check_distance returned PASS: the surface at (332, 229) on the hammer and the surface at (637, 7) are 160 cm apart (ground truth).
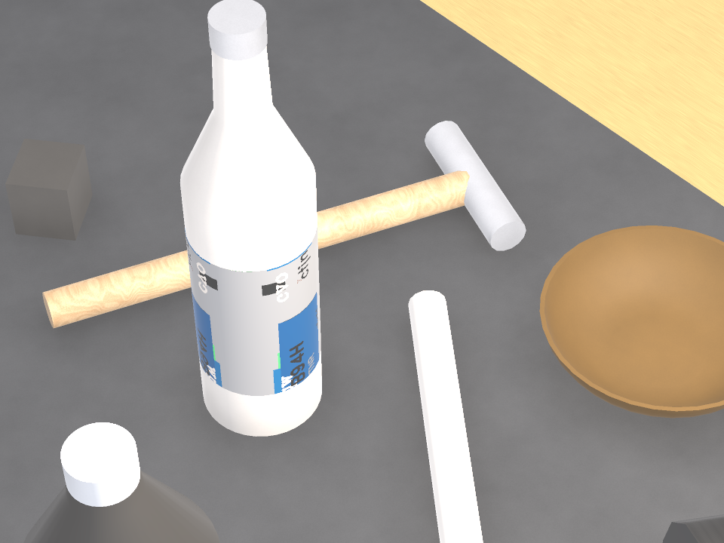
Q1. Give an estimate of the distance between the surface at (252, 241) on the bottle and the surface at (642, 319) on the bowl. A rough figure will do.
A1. Approx. 37 cm.

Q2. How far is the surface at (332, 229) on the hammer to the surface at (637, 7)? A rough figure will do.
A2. 160 cm.

